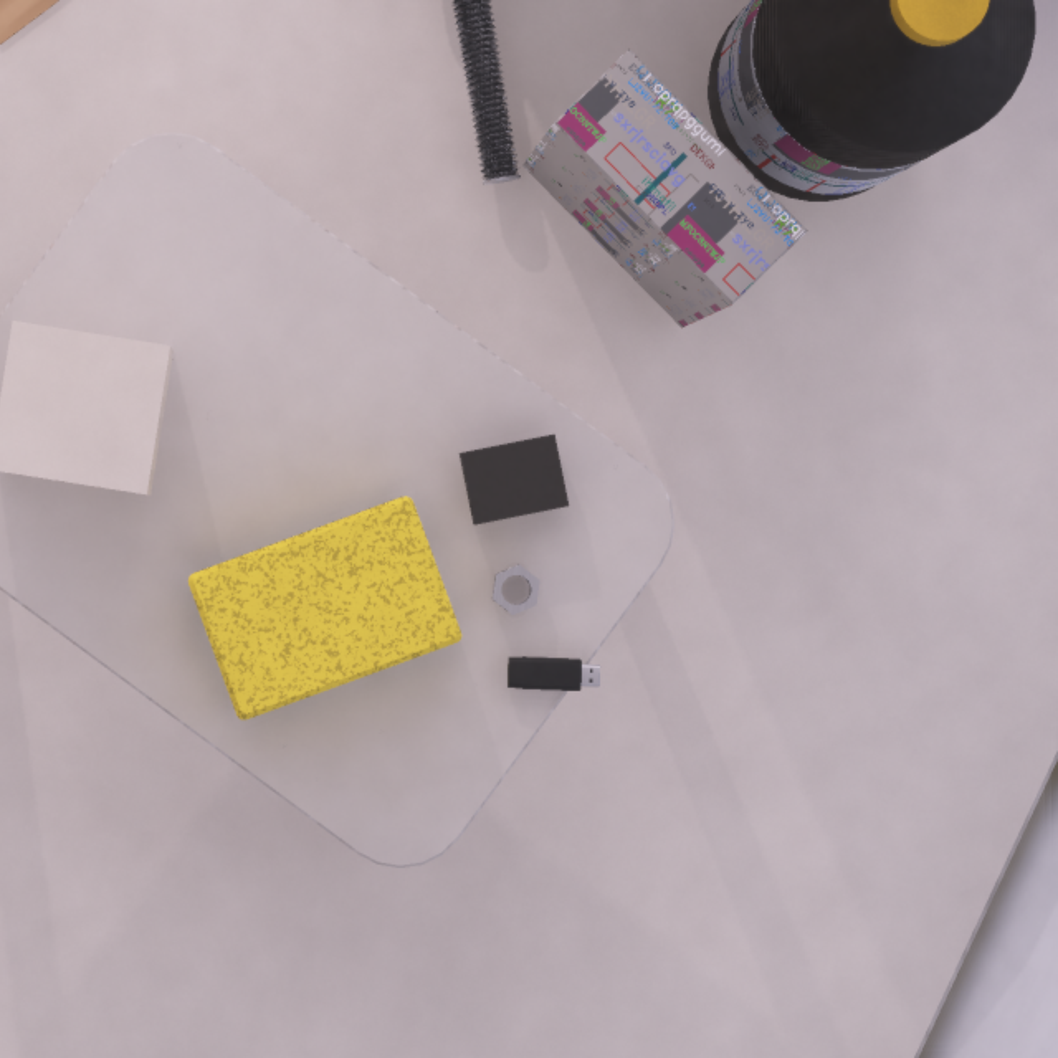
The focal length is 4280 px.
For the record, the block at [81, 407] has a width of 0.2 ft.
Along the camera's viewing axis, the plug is 5.4 ft out.
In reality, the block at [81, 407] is 0.2 ft wide.
